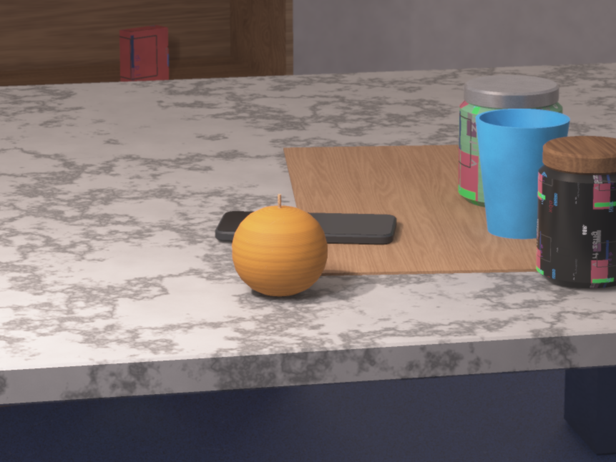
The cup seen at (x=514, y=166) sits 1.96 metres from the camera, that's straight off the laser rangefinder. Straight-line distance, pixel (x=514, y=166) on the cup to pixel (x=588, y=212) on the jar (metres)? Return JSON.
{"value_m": 0.16}

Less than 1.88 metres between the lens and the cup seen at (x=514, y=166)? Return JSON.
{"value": false}

